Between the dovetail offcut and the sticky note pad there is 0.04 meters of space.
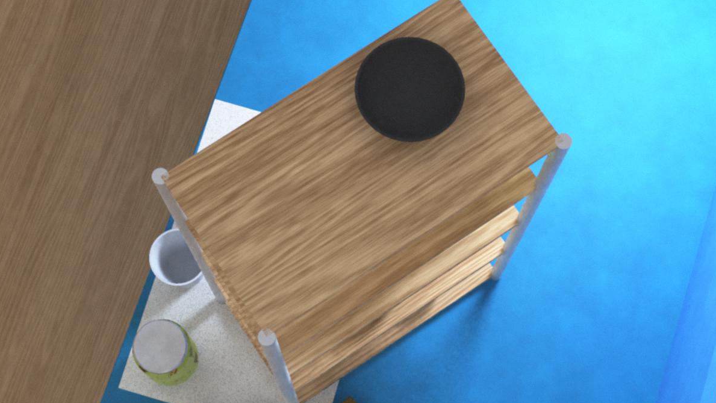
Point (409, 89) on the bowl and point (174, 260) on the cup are 0.81 meters apart.
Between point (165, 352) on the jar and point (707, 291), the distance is 0.79 meters.
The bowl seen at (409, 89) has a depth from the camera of 1.51 meters.
